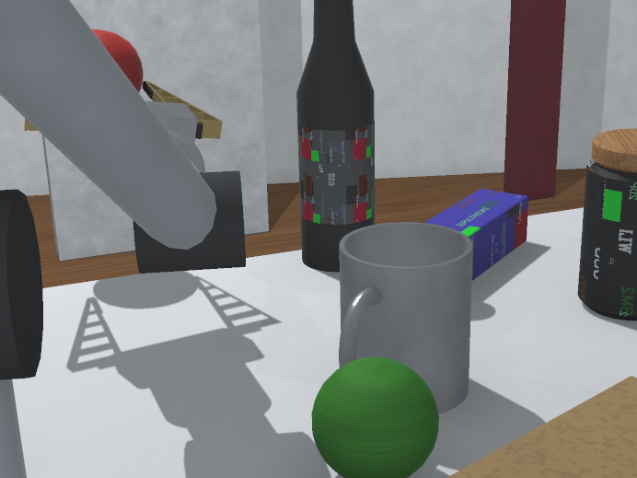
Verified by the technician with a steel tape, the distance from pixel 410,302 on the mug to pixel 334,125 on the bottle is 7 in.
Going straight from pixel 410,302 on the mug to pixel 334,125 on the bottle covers 7 in.
